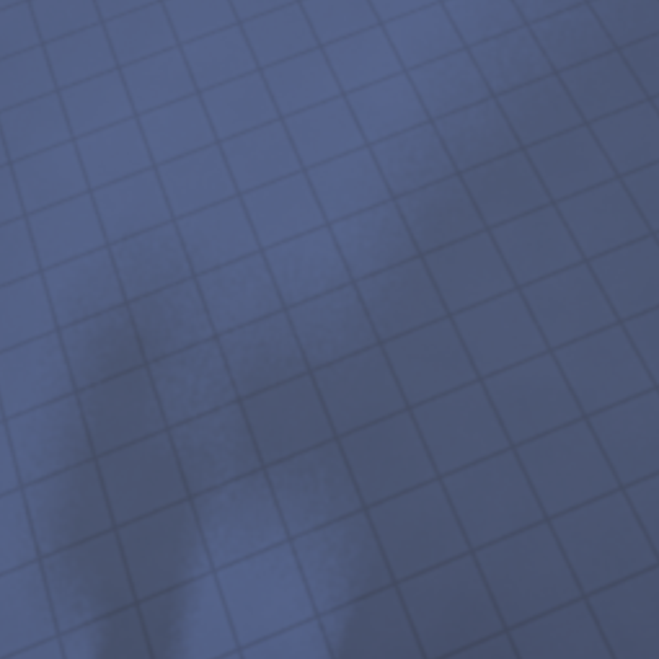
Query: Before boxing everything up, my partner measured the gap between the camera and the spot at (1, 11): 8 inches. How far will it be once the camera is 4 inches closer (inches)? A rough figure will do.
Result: 4 inches
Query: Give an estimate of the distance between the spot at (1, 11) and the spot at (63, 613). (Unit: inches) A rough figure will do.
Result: Approx. 5 inches
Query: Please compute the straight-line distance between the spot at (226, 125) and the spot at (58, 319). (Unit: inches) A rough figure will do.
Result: Approx. 2 inches
